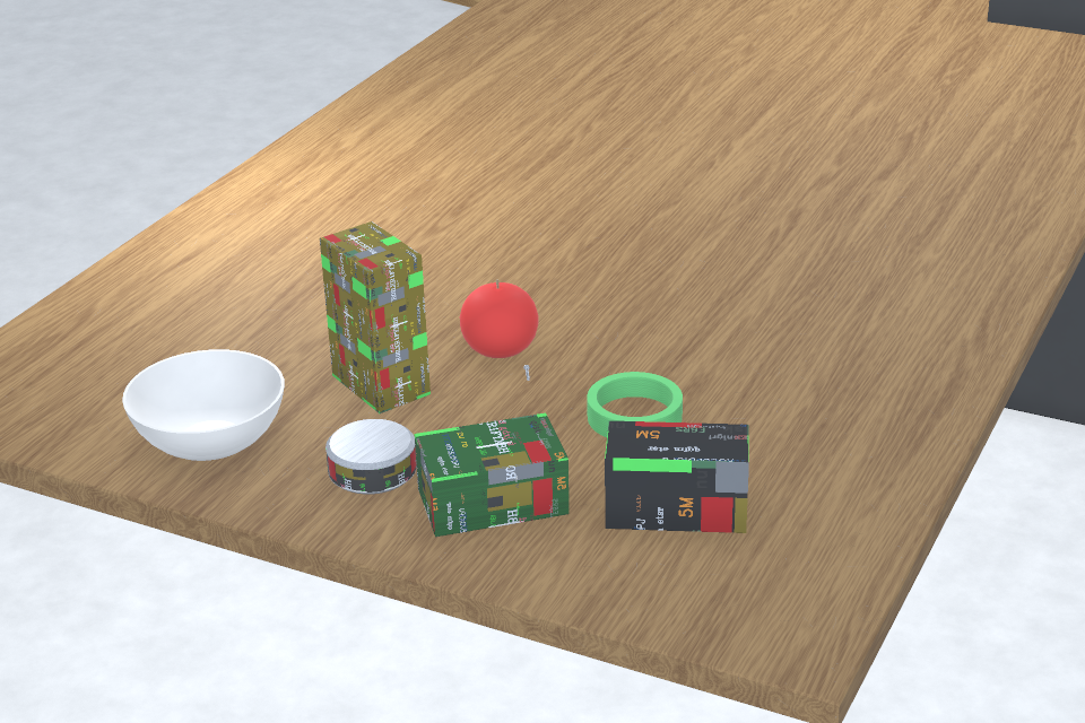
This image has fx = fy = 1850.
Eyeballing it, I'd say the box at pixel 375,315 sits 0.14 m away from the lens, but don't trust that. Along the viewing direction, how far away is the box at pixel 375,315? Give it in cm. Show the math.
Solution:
Actual size ≈ 18.9 cm
Opposite edges: (368, 223), (386, 411)
Size in pixels = √((386 − 368)² + (411 − 223)²) = 189 px
Distance from the camera = focal length × actual size ÷ size in pixels = 1850 × 18.9 ÷ 189 = 185.0 cm
